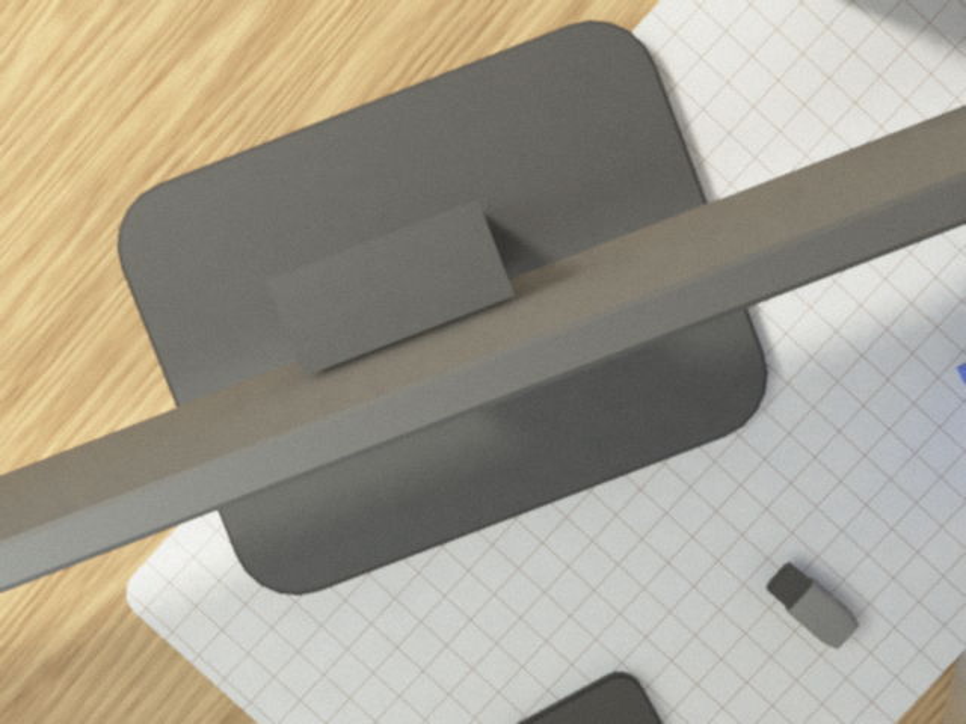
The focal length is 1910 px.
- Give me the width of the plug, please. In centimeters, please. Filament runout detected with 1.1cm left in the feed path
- ~1.6cm
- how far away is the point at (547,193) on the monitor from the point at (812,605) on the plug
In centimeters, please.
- ~18.9cm
